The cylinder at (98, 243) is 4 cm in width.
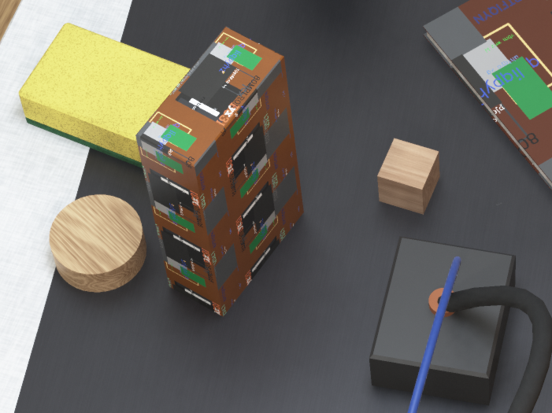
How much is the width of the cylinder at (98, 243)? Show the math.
Real size = 4.0 cm (given)
So the width is 4.0 cm.
